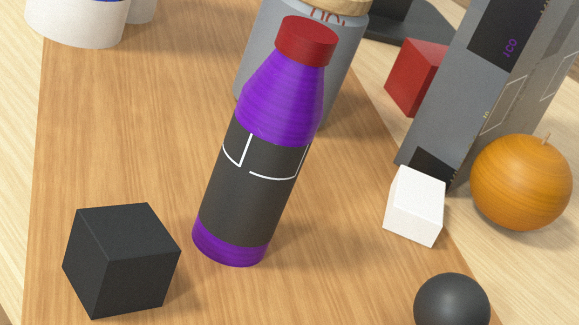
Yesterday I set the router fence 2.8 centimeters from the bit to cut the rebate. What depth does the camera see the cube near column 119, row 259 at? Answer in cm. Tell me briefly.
The depth is 36.5 cm.
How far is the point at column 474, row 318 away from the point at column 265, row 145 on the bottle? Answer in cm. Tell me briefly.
Just about 14.6 cm.
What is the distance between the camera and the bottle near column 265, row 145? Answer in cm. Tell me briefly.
41.1 cm or so.
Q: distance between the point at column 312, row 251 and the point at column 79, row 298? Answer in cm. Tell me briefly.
About 15.5 cm, straight-line.
